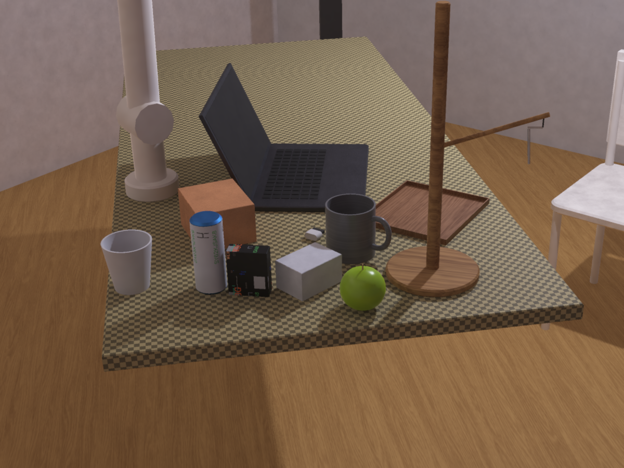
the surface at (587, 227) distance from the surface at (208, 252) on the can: 2.56 m.
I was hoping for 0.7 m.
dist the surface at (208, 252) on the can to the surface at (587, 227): 2.56 m.
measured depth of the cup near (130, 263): 1.51 m.
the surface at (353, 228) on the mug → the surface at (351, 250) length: 0.04 m.
